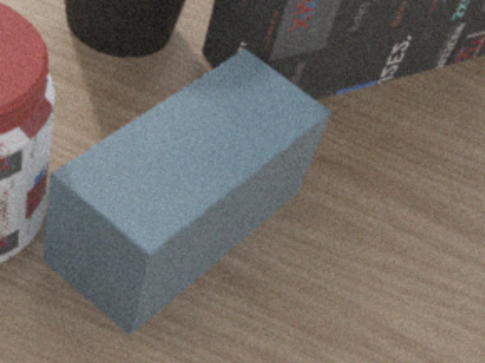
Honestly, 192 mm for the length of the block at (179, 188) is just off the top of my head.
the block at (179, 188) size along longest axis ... 137 mm
